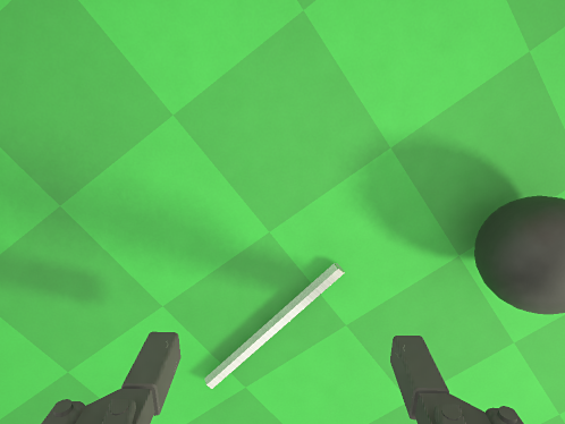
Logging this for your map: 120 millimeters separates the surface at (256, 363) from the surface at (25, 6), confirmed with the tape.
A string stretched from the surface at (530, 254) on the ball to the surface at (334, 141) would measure 56 millimeters.
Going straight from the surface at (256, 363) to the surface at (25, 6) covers 120 millimeters.
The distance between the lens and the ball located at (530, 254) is 92 millimeters.
